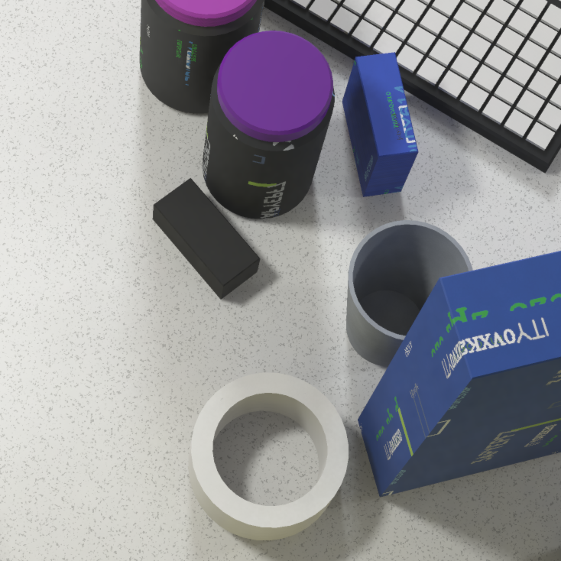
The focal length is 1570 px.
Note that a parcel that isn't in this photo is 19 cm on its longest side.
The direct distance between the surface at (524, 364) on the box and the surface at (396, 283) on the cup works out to 31.9 cm.
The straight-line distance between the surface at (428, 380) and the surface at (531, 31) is 41.4 cm.
